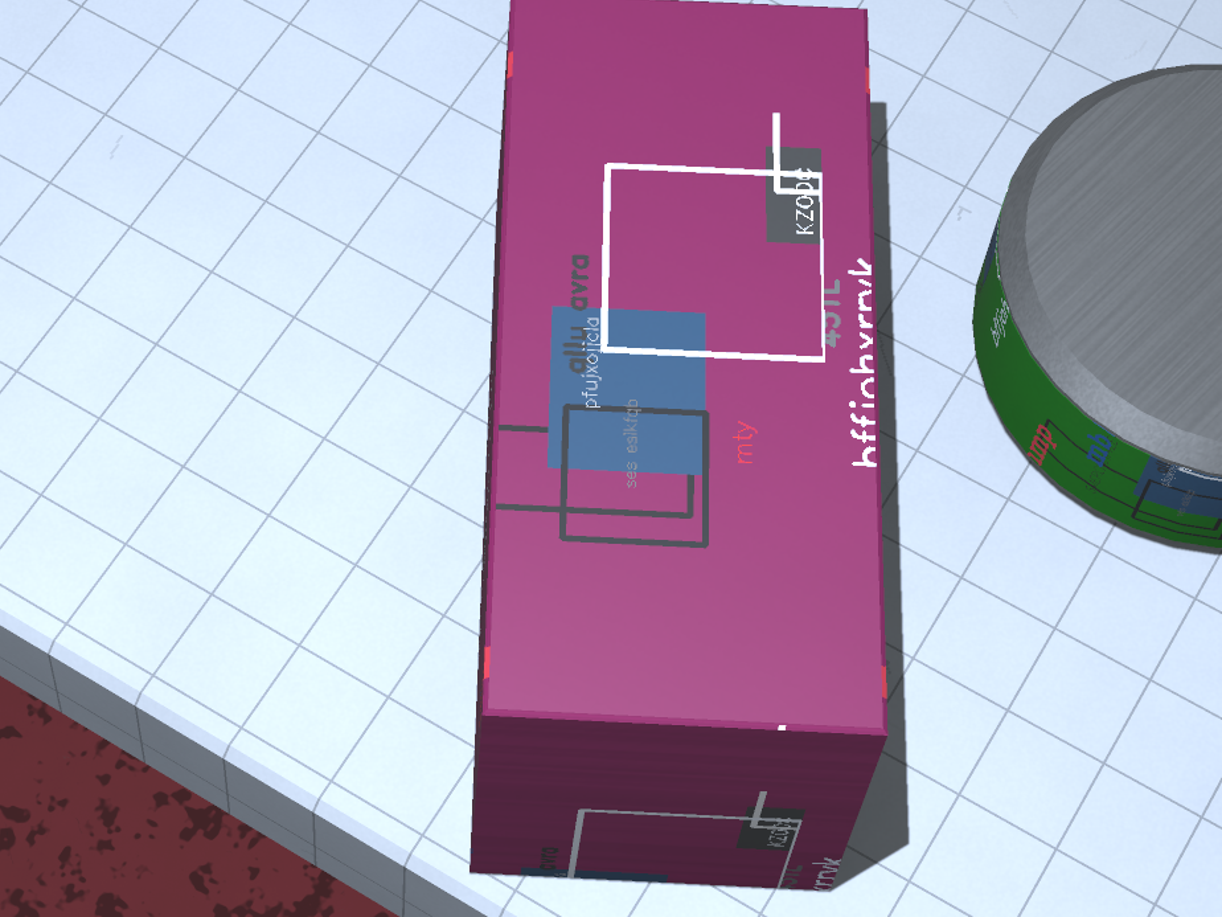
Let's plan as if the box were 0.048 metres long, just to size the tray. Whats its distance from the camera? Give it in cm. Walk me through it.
Physical span ≈ 14.7 cm
Edge pixels: (675, 881), (710, 2)
Span in the image = sqrt((710 - 675)^2 + (881 - 2)^2) = 880 px
Focal length ≈ 3150 px
Distance = focal length * physical span / span in the image = 3150 * 14.7 / 880 = 52.6 cm
